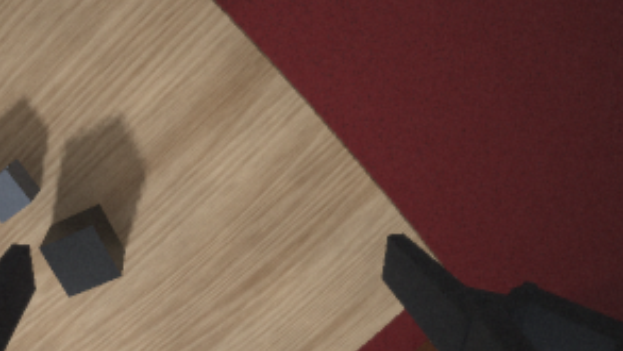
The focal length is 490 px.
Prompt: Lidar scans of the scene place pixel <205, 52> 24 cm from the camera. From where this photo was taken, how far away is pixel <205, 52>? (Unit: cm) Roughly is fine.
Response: 24 cm

